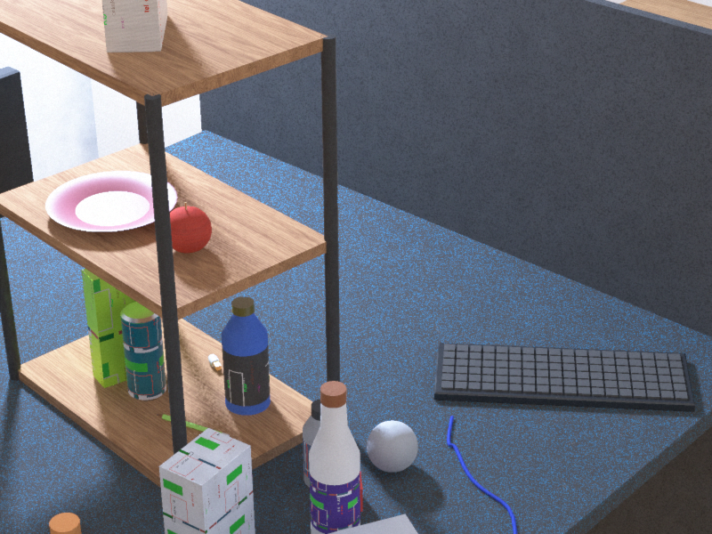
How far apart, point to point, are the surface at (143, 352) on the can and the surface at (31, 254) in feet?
Roughly 1.7 feet in a straight line.

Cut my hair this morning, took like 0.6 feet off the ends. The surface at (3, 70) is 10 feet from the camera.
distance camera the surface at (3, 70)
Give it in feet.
The answer is 10 feet.

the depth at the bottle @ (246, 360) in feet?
7.1 feet.

